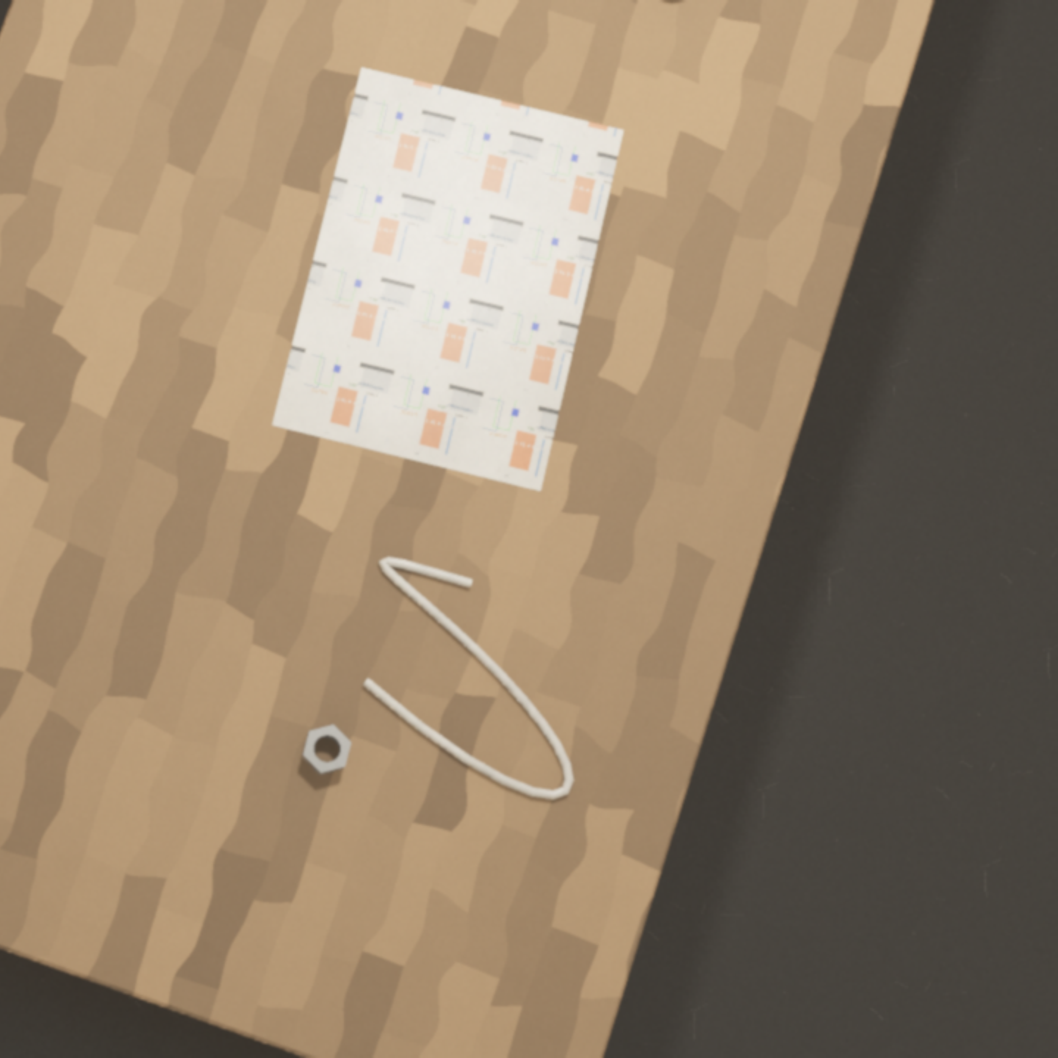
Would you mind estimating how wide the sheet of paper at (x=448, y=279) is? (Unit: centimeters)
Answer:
21
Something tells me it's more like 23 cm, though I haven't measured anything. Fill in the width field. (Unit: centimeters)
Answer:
21
